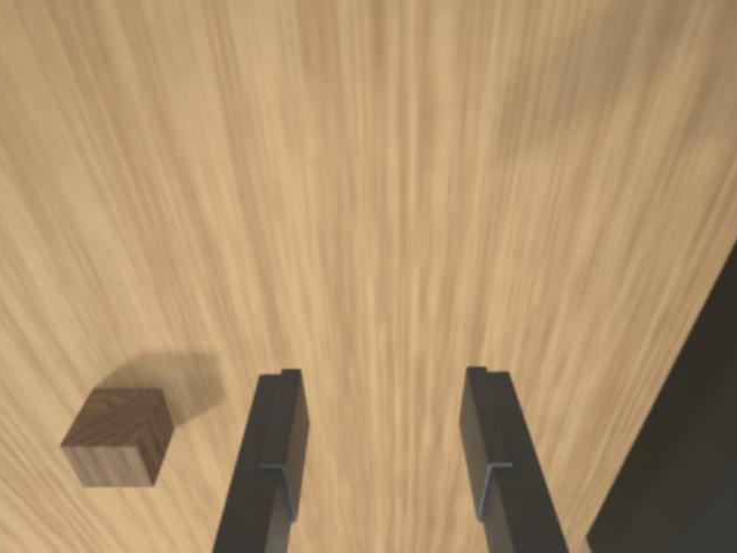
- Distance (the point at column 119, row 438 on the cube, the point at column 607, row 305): 23.1 cm
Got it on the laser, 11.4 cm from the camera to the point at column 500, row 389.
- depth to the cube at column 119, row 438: 19.1 cm
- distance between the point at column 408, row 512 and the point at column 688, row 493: 42.6 cm
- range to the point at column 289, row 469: 10.2 cm
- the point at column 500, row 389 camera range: 11.4 cm
